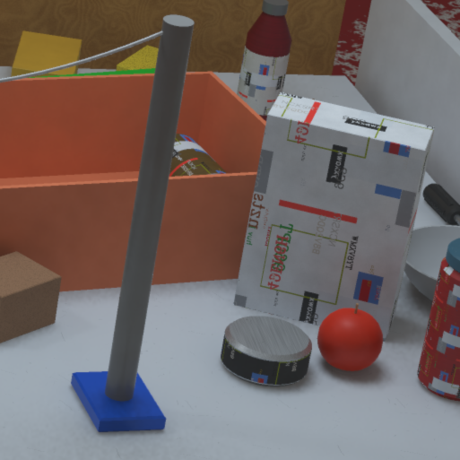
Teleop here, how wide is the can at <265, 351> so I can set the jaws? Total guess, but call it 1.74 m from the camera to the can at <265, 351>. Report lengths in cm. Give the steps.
Depth ≈ 229.0 cm
Opposite edges: (222, 343), (310, 359)
Apparent span = √((310 − 222)² + (359 − 343)²) = 89 px
Focal length ≈ 2400 px
Real span = depth × apparent span / focal length = 229.0 × 89 / 2400 = 8.5 cm
